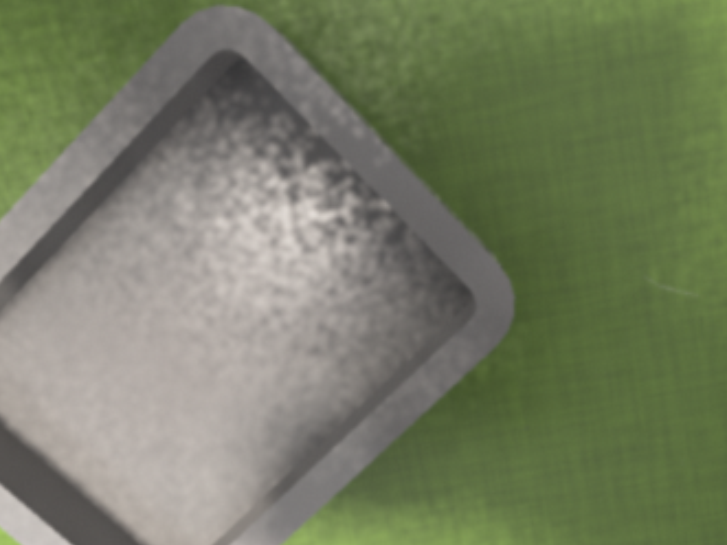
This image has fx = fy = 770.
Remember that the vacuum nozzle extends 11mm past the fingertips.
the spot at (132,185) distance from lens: 148mm.
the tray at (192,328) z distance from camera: 151mm.
